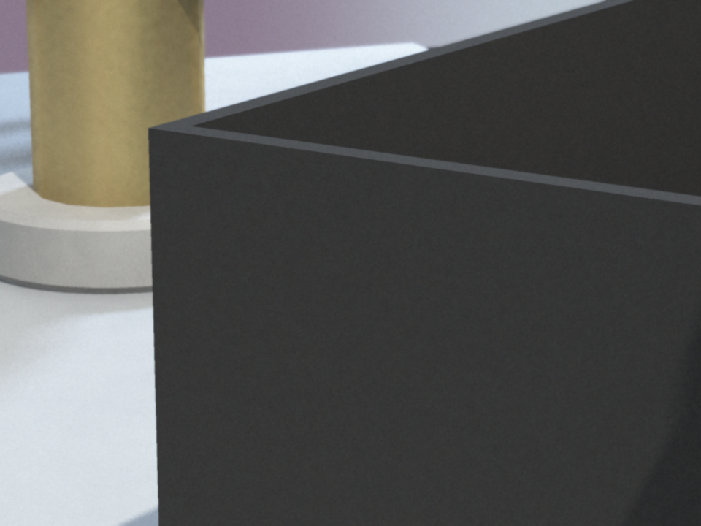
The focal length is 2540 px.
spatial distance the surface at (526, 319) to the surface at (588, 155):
27 centimeters
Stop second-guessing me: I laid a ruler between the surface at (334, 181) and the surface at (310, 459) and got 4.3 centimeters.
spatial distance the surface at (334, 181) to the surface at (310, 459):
4.3 centimeters
